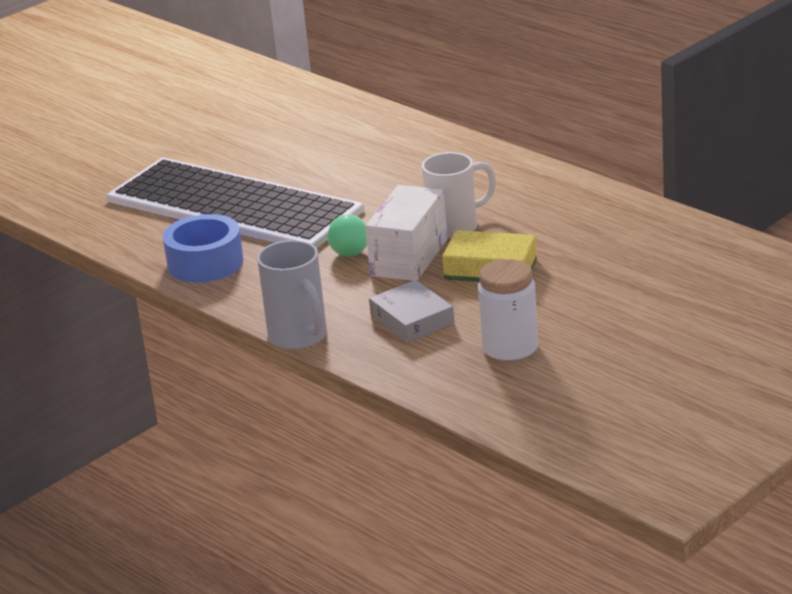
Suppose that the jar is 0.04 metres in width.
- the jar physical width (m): 0.04
